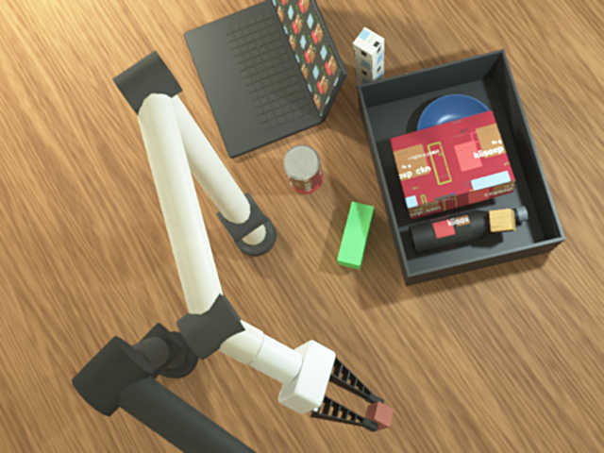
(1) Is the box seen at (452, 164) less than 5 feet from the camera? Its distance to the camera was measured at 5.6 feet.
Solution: No.
